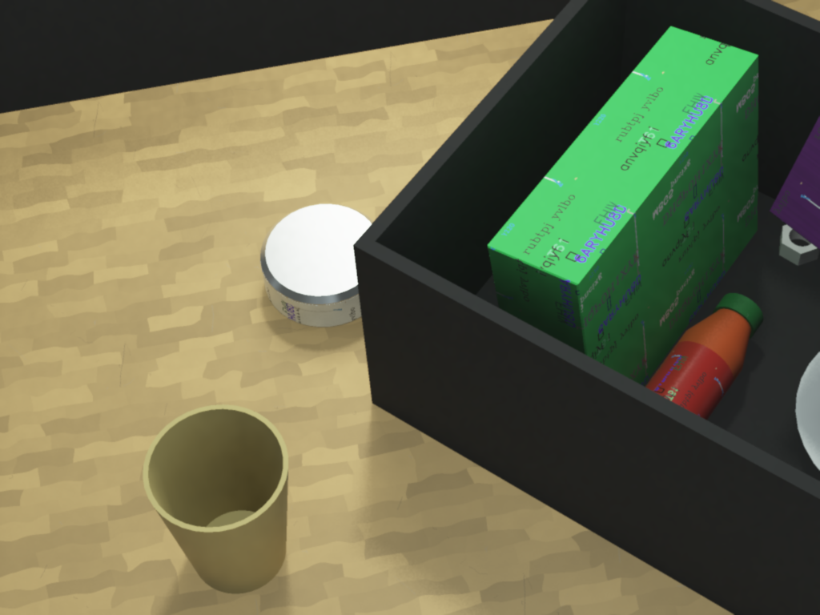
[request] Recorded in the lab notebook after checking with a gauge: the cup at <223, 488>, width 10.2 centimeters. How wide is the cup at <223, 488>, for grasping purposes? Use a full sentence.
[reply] The physical width of the cup at <223, 488> comes out to 10.2 centimeters.
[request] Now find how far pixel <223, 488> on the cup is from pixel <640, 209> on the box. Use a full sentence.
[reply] The segment joining pixel <640, 209> on the box and pixel <223, 488> on the cup has a length of 40 centimeters.
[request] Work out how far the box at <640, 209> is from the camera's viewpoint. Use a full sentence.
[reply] The box at <640, 209> has a depth from the camera of 124.8 centimeters.
